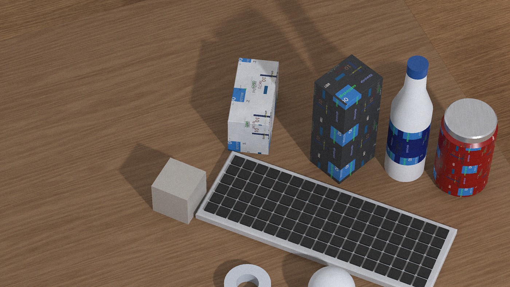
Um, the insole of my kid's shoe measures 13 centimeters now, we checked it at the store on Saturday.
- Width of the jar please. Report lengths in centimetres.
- Somewhere near 8 centimeters.
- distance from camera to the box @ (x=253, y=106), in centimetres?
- Looks like 233 centimeters.
